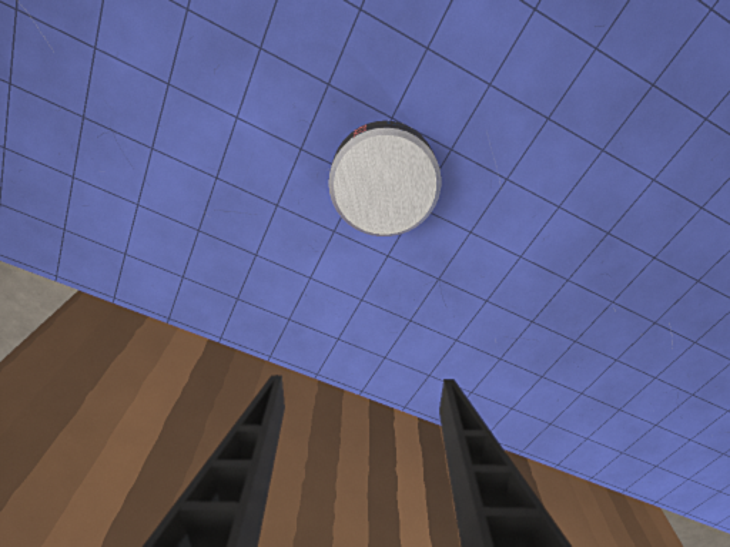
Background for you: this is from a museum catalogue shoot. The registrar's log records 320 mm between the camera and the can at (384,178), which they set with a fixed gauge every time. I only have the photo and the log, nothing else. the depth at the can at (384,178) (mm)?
320 mm
